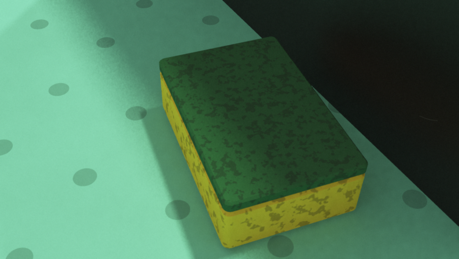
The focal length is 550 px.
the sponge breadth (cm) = 7.1
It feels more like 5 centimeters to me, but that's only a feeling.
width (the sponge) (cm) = 7.1
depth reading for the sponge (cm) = 24.4
